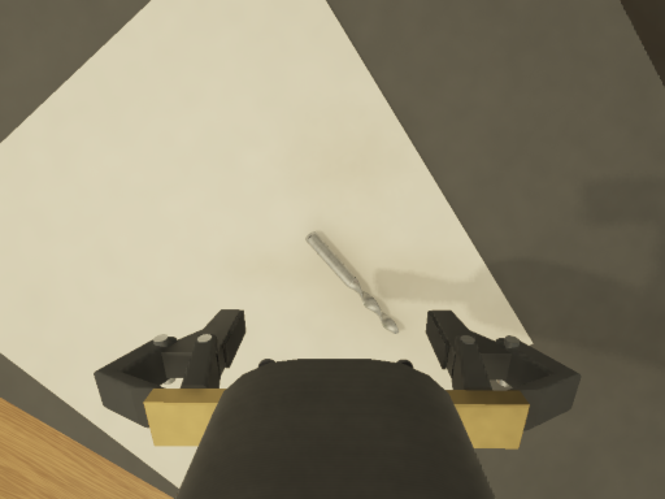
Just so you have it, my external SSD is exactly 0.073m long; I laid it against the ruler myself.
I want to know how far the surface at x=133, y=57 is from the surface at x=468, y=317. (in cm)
around 28.3 cm

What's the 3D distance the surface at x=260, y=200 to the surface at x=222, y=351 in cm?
around 12.5 cm

